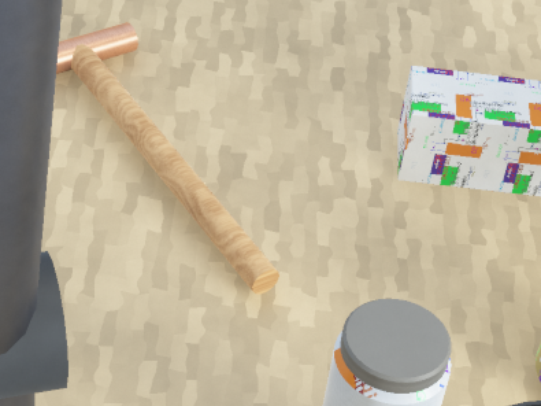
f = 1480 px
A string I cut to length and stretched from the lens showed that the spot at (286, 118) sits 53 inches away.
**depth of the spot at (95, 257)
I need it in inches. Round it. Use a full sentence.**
The camera sees the spot at (95, 257) at a depth of 47 inches.

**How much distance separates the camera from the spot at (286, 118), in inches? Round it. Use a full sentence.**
In camera coordinates, the spot at (286, 118) has a depth of 53 inches.

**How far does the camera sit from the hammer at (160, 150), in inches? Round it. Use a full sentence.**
The camera depth at the hammer at (160, 150) is 50 inches.

